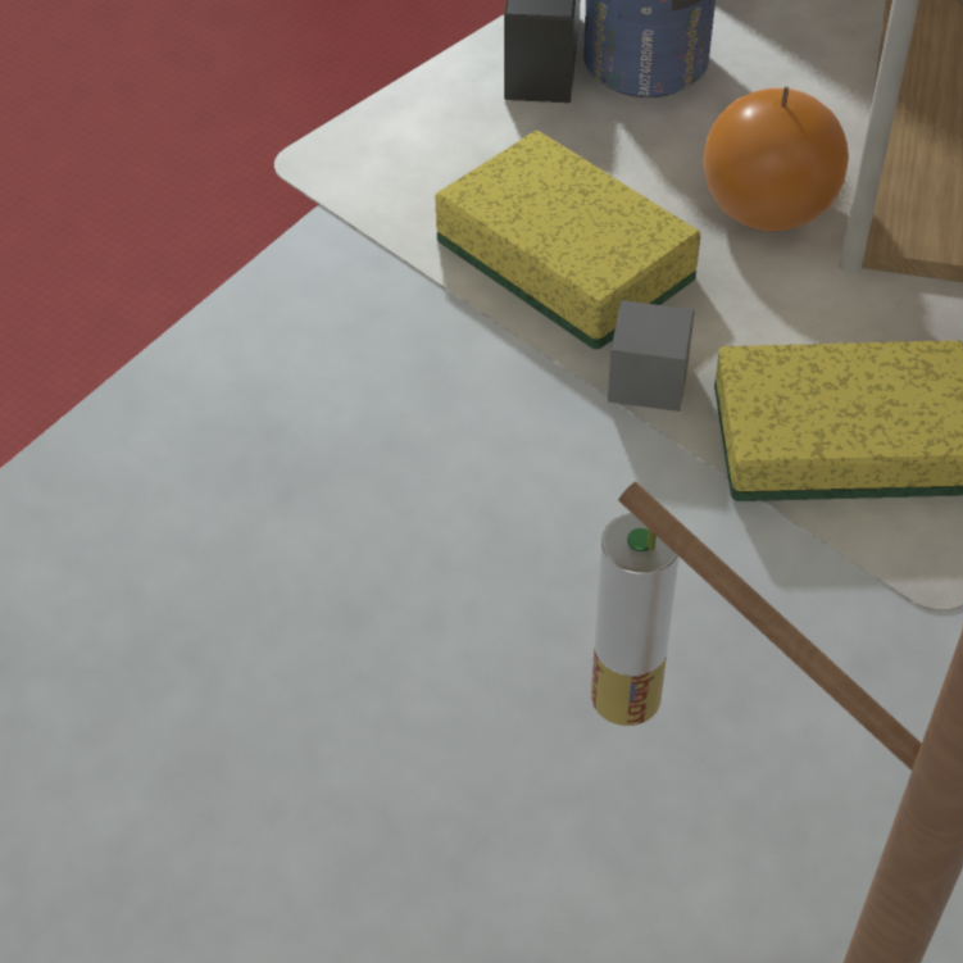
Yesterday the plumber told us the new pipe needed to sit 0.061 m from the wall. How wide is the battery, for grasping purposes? 0.017 m
